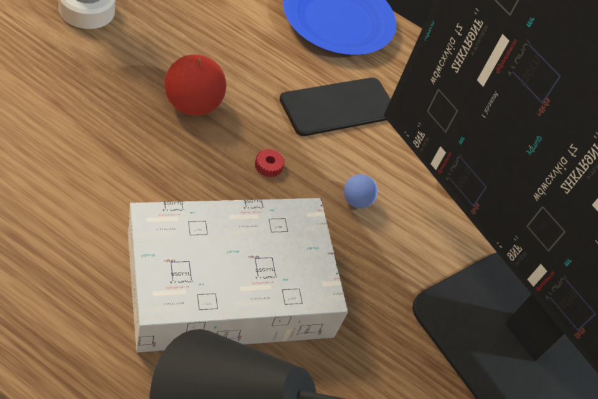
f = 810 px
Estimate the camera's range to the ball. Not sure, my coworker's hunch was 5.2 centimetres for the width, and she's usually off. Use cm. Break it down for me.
Actual span ≈ 4.1 cm
Edges: (348, 203), (372, 179)
Span in the image = √((372 - 348)² + (203 - 179)²) = 34 px
Depth = focal length · actual span / span in the image = 810 · 4.1 / 34 = 97.7 cm
